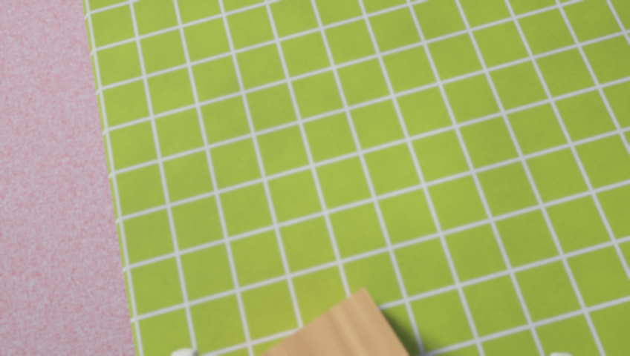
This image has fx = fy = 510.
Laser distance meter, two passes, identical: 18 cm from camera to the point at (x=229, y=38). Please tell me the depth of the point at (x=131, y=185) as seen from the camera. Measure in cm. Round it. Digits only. 17
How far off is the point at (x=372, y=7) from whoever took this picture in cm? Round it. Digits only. 18
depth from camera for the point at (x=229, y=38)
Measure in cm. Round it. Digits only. 18
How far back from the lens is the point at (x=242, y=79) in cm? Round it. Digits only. 18
